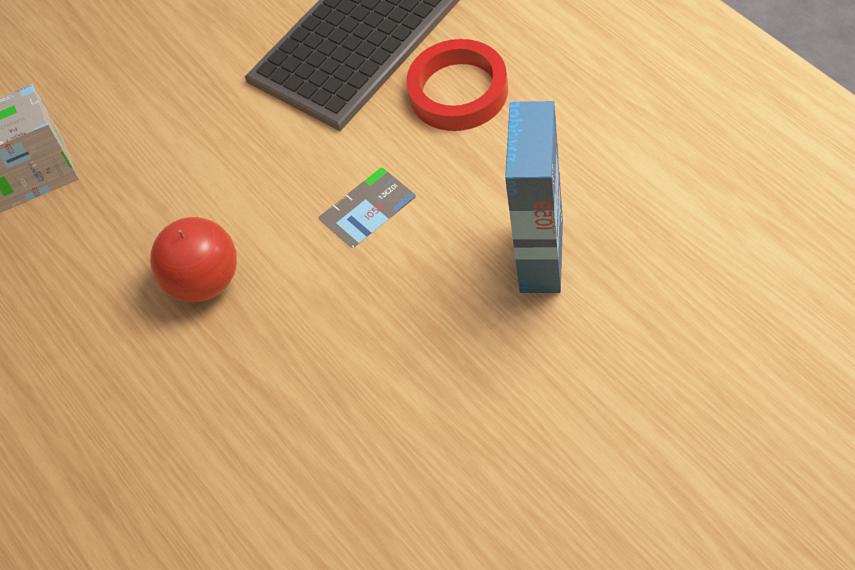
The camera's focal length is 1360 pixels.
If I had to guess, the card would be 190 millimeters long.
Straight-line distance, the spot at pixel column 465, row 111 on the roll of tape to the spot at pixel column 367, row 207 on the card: 139 millimeters.
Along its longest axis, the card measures 85 millimeters.
